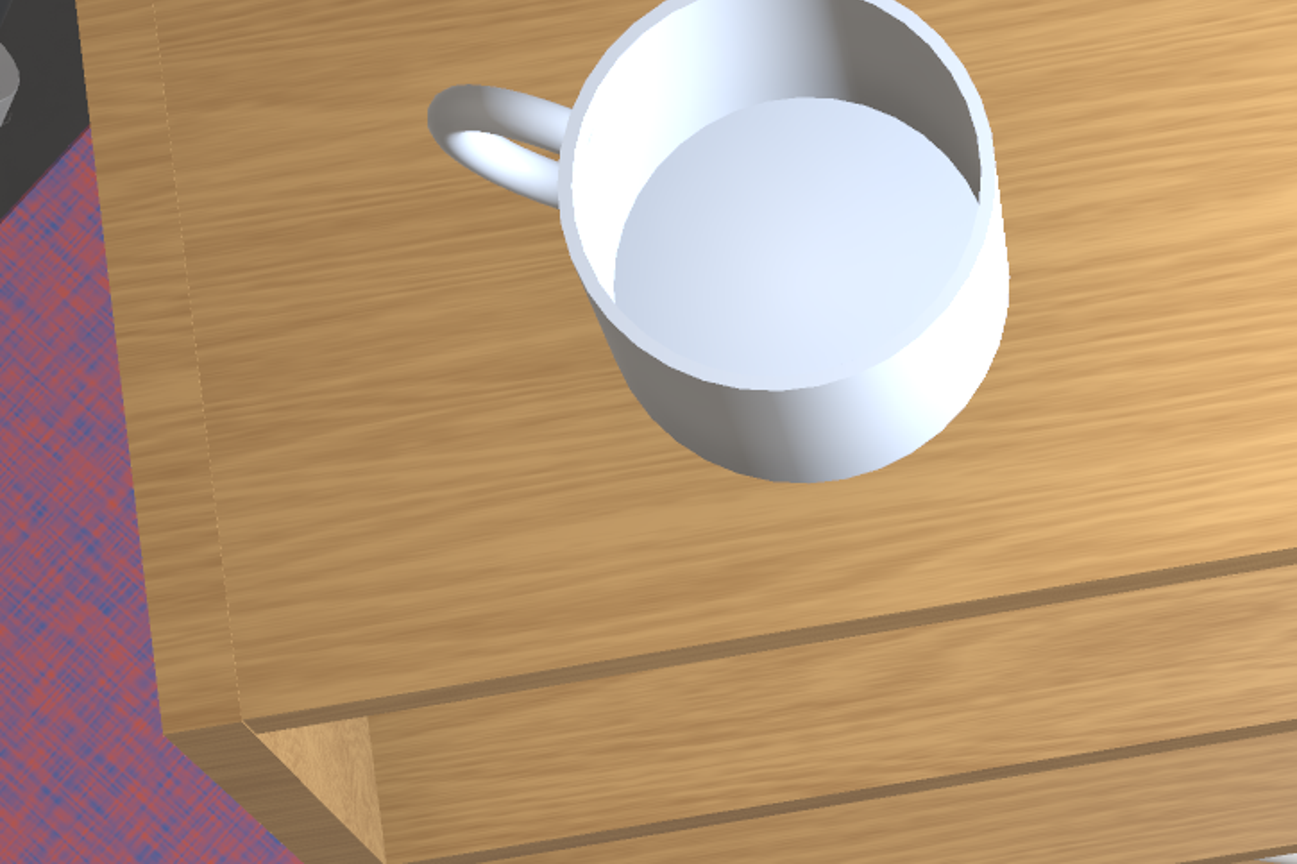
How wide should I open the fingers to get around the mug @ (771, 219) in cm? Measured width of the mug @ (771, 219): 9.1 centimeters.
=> In reality, the mug @ (771, 219) is 9.1 centimeters wide.
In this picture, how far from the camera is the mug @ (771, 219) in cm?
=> In camera coordinates, the mug @ (771, 219) has a depth of 110.1 centimeters.
